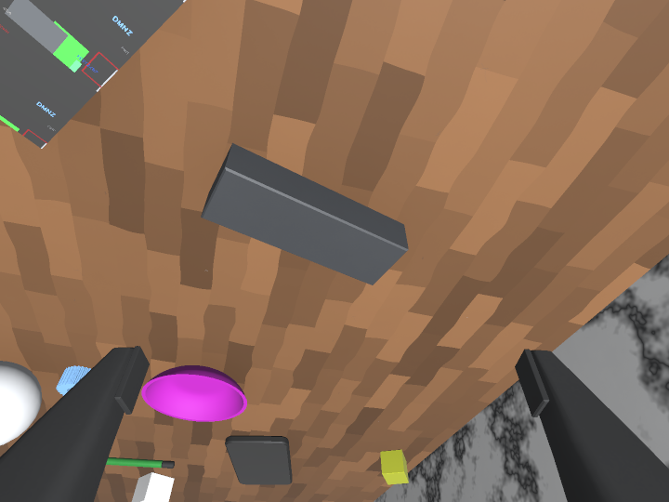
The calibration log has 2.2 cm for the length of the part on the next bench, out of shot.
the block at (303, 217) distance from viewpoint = 22 cm
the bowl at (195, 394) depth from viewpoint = 39.5 cm
